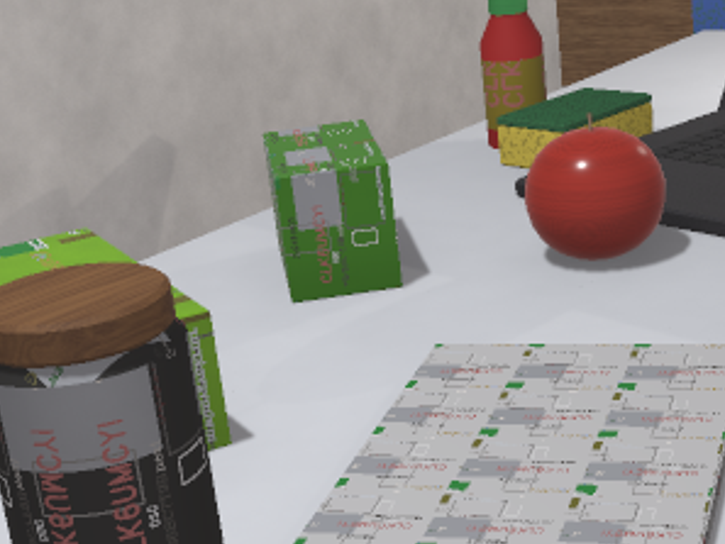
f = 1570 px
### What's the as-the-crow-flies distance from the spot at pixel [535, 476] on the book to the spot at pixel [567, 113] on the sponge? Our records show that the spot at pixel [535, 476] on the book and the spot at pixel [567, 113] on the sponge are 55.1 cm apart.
55.1 cm

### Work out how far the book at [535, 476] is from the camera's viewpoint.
64.9 cm

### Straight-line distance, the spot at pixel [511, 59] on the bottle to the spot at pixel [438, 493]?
61.6 cm

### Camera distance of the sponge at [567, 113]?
115.6 cm

